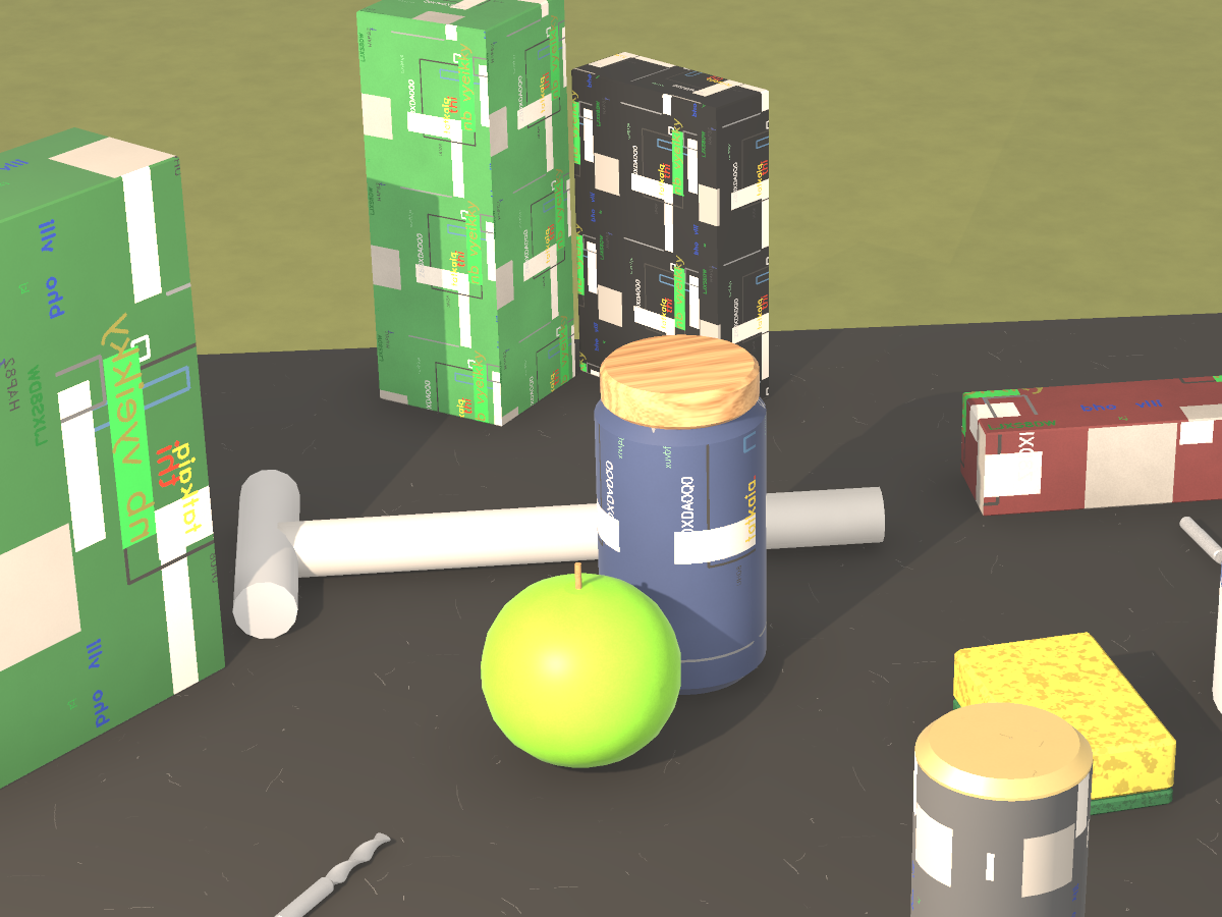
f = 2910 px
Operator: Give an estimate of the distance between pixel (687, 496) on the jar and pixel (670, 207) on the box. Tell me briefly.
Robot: Close to 29 centimeters.
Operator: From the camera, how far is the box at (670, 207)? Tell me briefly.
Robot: Around 138.3 centimeters.
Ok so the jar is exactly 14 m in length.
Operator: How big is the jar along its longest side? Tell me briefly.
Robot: Roughly 14.3 centimeters. The 14 m figure must have the wrong number or unit.
